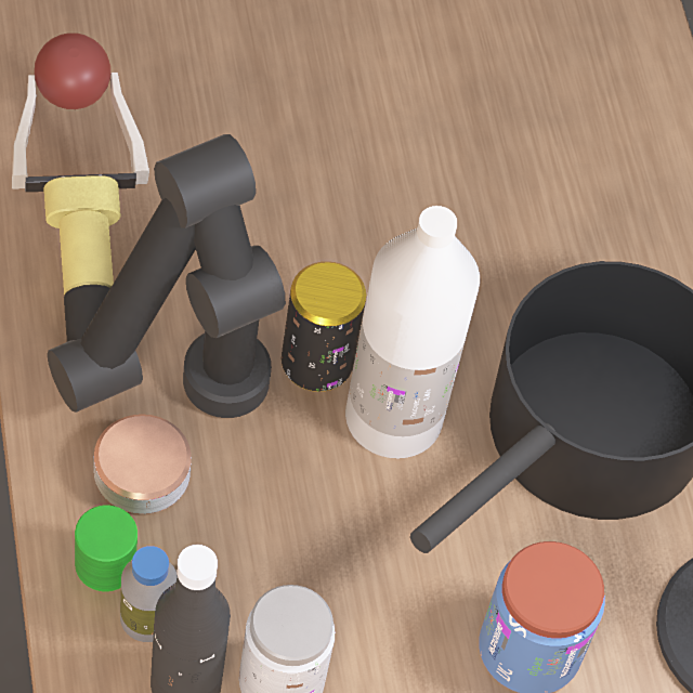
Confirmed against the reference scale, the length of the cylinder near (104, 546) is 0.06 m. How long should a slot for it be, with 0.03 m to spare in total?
0.09 m.
